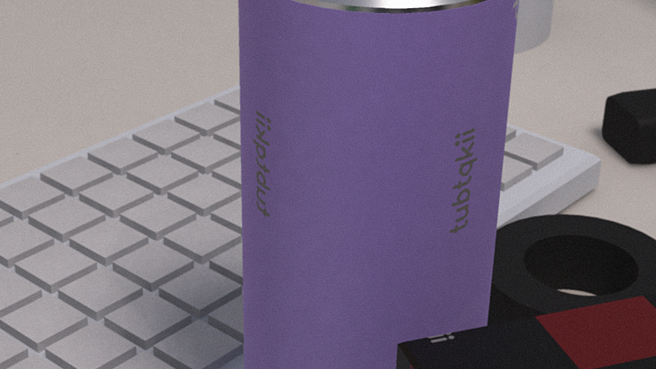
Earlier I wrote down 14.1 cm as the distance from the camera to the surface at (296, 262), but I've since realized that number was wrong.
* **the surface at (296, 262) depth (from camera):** 24.4 cm.
